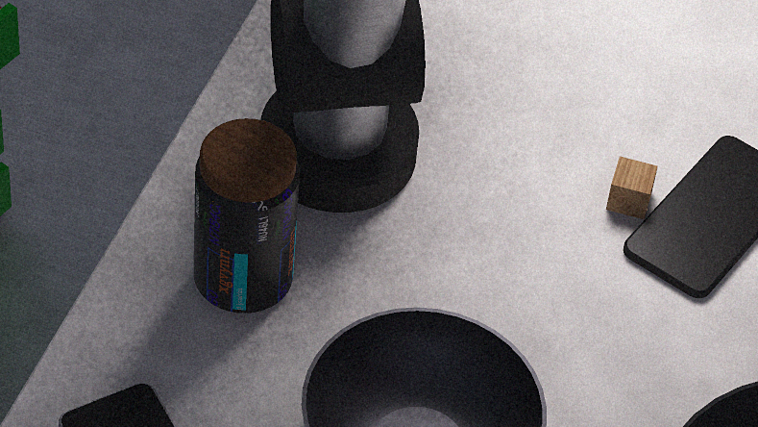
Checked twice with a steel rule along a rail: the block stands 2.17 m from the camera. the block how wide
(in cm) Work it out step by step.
Distance from the camera = 217.0 cm (given)
Edges: (612, 182), (650, 192)
Size in pixels = √((650 − 612)² + (192 − 182)²) = 39 px
Focal length ≈ 2440 px
Physical size = distance from the camera × size in pixels / focal length = 217.0 × 39 / 2440 = 3.5 cm
